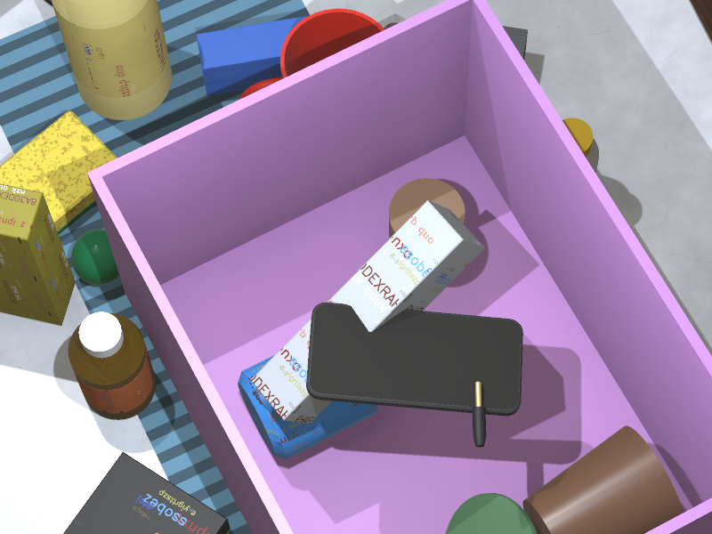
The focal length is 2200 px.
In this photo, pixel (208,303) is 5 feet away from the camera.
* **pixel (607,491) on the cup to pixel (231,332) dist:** 1 foot
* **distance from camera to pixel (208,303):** 5 feet
